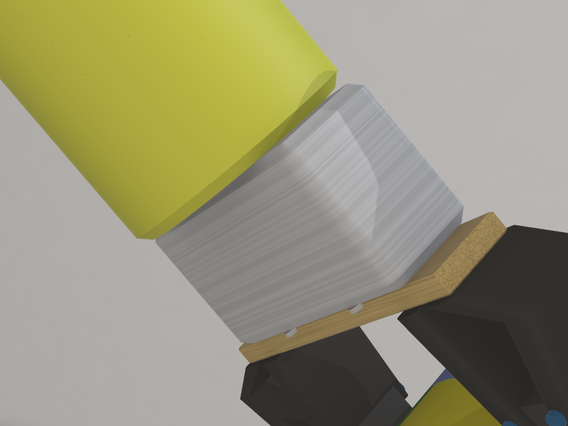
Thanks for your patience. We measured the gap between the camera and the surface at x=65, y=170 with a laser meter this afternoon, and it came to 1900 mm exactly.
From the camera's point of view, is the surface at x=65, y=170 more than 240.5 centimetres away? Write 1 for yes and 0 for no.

0

